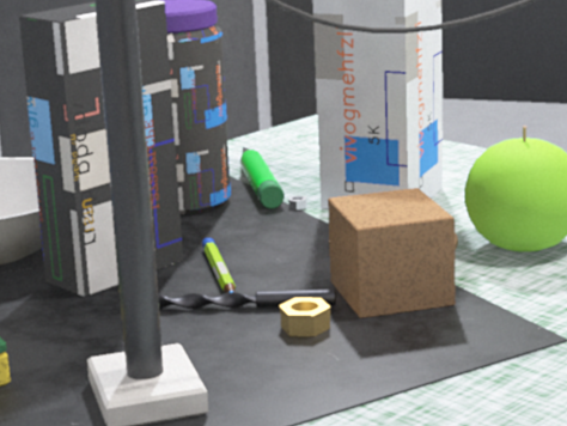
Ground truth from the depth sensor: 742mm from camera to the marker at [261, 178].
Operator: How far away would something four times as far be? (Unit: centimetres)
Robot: 296.8
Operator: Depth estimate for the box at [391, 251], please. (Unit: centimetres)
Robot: 57.7
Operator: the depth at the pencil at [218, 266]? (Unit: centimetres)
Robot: 63.6
